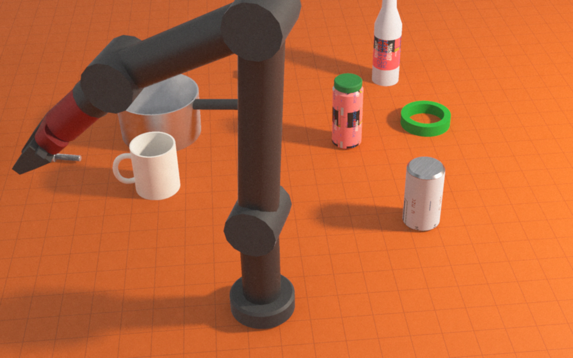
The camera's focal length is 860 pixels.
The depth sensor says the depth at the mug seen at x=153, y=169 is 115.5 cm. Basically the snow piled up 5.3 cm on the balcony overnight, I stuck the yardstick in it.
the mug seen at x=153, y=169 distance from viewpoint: 115.5 cm
